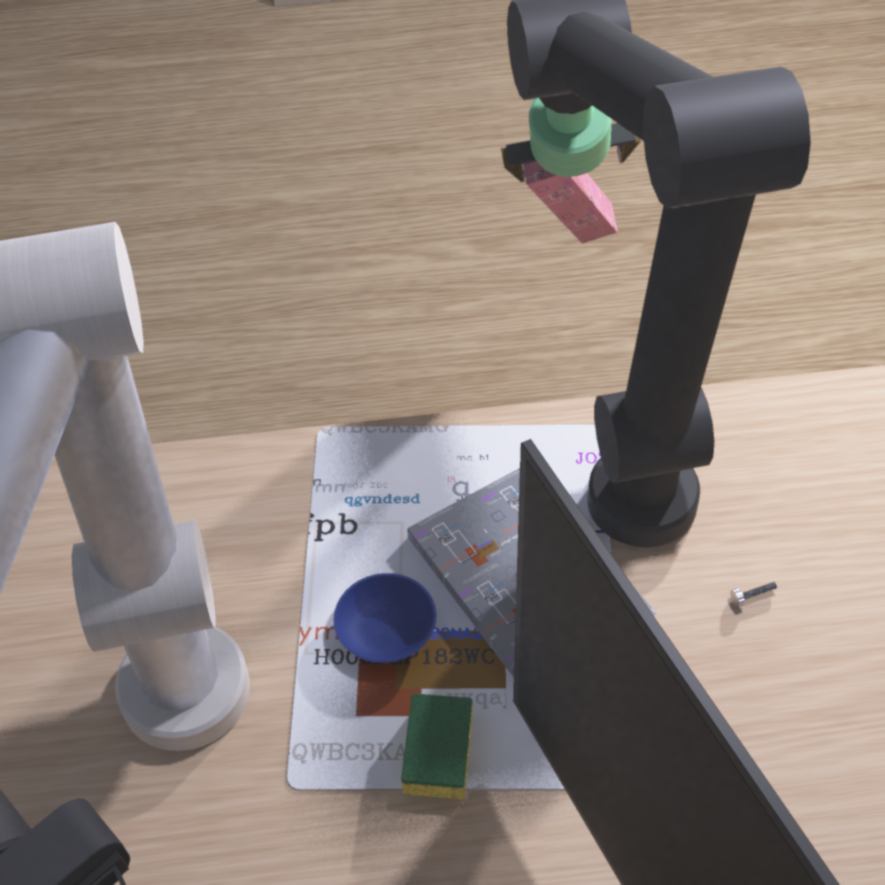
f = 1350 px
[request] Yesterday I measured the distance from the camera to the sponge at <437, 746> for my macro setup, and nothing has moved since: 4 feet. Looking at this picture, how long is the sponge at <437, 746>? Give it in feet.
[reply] 0.3 feet
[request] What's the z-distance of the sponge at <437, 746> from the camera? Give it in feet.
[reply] 4 feet
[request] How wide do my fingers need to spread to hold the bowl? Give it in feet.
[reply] 0.3 feet
